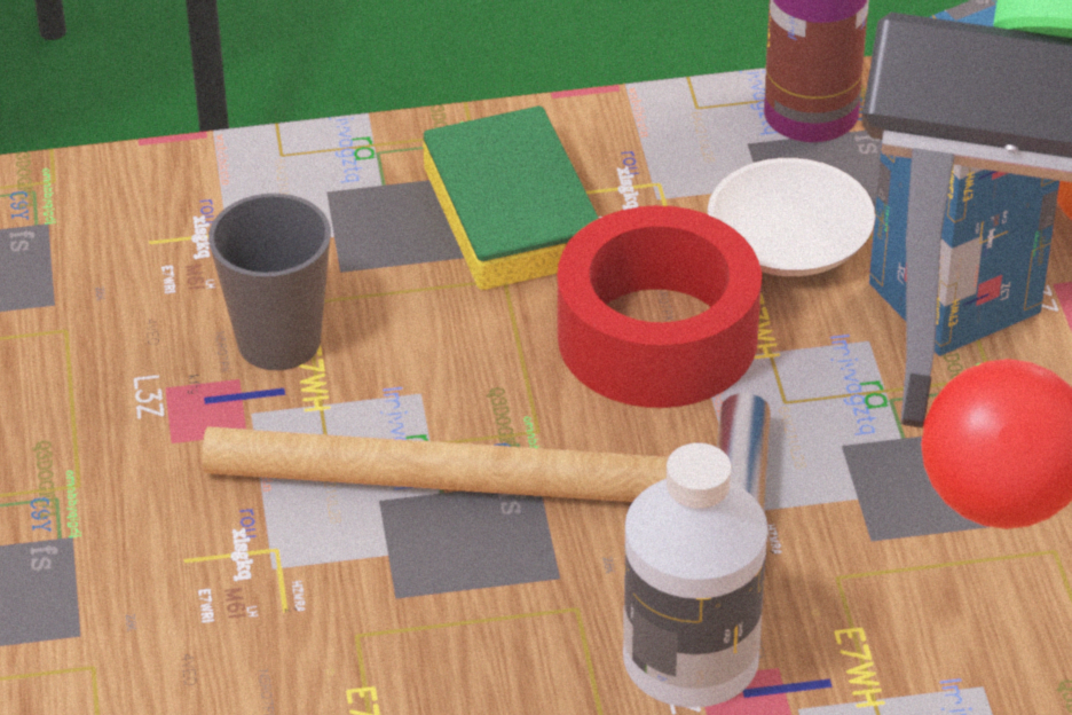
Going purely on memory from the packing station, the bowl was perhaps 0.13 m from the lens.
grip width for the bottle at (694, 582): 0.07 m
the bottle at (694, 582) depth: 1.55 m
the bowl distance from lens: 1.86 m
